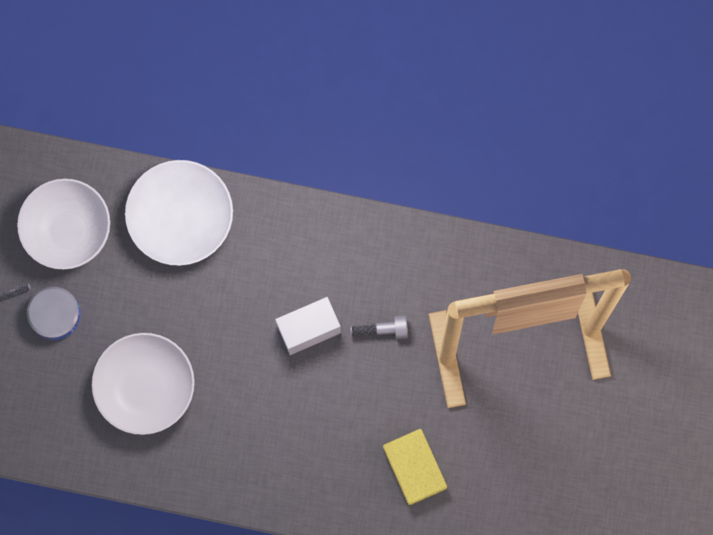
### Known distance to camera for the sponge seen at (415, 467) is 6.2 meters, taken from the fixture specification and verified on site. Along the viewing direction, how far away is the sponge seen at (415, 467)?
6.2 meters

